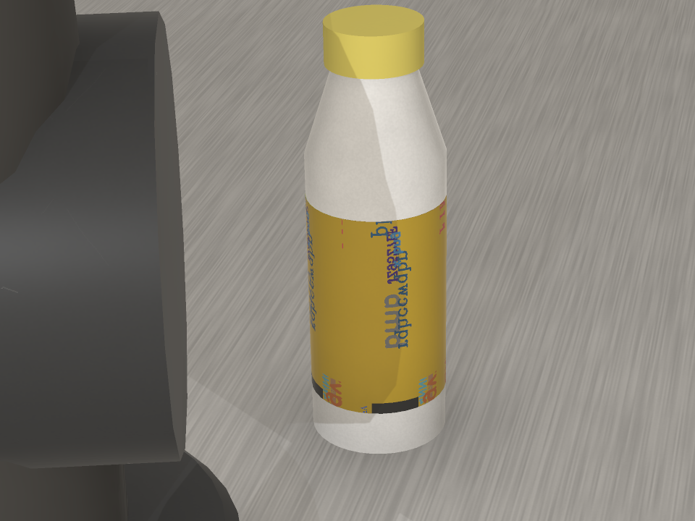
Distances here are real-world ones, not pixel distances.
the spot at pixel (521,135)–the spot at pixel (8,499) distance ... 43.4 centimetres
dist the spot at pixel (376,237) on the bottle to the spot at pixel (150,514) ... 11.1 centimetres
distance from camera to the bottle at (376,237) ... 50.2 centimetres
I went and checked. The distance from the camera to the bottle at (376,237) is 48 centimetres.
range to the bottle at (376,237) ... 48 centimetres
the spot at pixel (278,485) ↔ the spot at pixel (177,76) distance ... 36.6 centimetres
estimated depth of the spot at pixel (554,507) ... 48.5 centimetres
